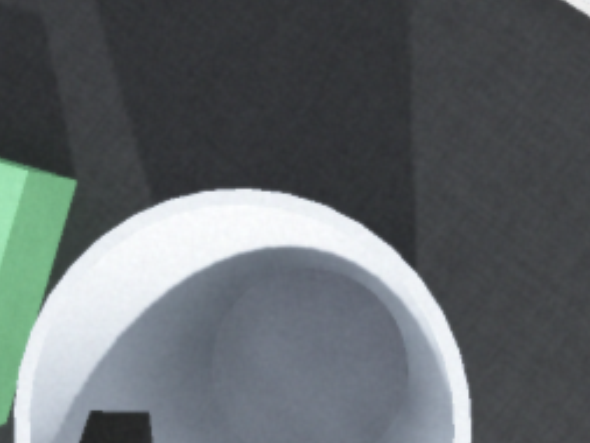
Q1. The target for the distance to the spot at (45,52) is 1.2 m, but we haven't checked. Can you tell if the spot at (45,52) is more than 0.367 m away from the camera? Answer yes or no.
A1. no

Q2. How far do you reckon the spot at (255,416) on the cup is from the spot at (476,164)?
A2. 0.093 m

